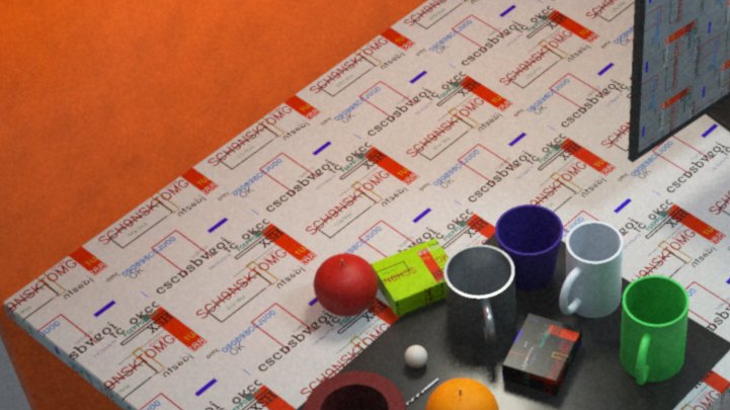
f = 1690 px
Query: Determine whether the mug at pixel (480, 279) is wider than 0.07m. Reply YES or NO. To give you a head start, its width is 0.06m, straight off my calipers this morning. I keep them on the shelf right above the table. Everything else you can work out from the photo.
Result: NO
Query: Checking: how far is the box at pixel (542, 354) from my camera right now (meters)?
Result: 1.5m
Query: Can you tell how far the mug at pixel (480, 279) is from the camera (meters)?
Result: 1.56m
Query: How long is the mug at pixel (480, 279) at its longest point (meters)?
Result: 0.09m
